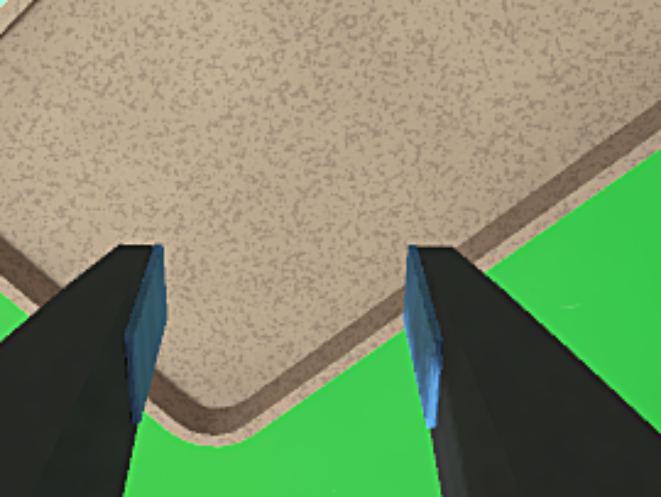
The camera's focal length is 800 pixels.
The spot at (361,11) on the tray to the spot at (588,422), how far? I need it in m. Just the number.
0.235
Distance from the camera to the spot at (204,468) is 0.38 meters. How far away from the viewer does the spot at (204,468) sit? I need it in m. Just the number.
0.38
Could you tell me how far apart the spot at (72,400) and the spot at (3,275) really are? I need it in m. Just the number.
0.252
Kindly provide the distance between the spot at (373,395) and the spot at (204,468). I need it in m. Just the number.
0.087
